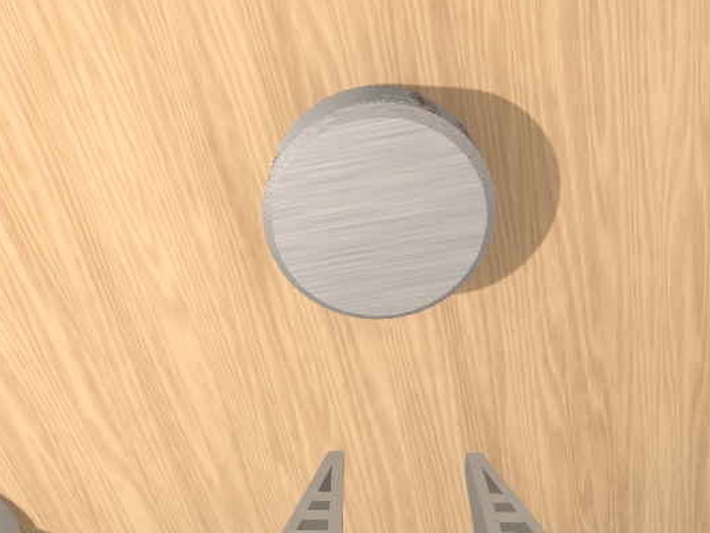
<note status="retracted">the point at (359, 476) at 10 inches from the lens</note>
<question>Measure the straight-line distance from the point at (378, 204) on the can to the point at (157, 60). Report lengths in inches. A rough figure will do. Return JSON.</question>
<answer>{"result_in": 4}</answer>
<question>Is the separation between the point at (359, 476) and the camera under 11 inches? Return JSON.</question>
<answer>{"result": false}</answer>
